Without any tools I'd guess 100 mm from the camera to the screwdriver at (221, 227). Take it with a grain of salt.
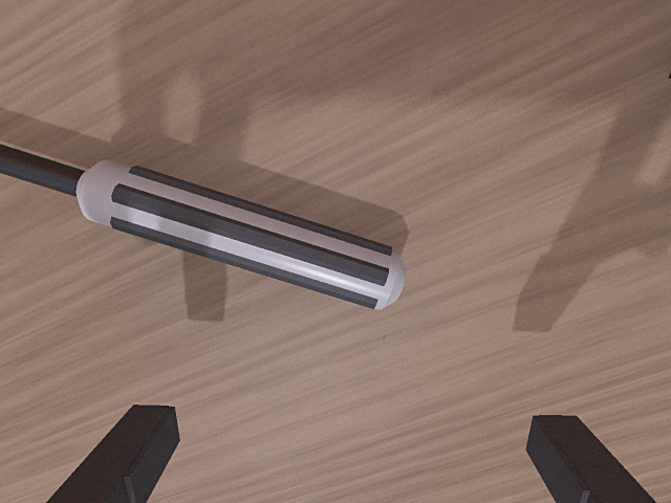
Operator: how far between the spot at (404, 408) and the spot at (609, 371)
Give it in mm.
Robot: 59
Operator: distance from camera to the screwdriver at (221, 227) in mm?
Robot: 78
